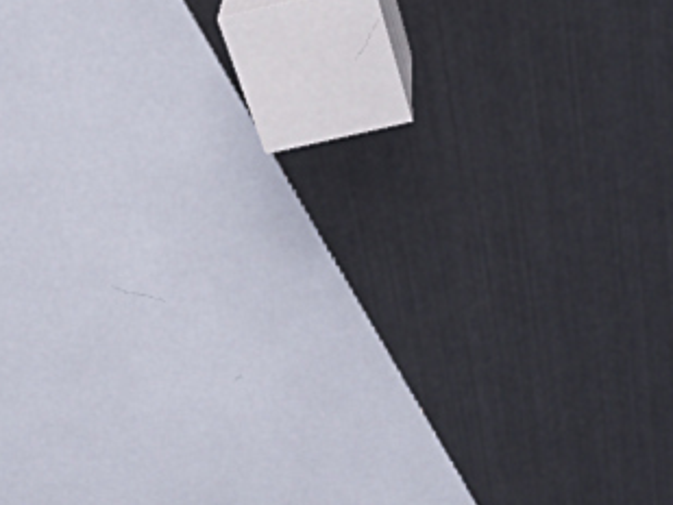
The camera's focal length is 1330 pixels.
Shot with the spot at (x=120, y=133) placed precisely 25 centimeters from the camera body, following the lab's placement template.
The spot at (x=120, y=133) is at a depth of 25 centimeters.
